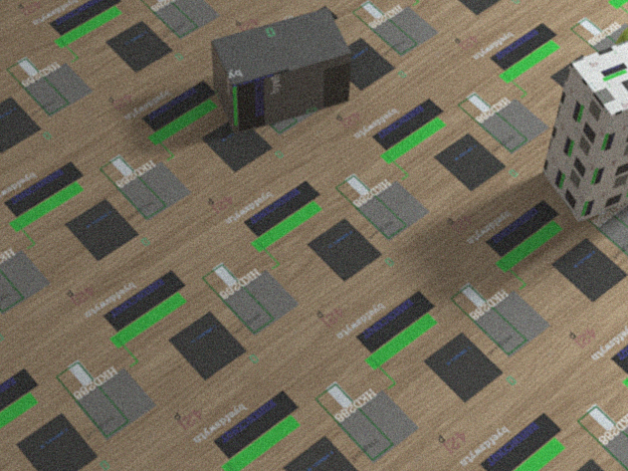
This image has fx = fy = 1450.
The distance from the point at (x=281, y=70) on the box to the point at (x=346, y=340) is 0.27 m.
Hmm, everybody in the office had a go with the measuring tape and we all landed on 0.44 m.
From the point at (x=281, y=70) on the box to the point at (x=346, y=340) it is 0.44 m.
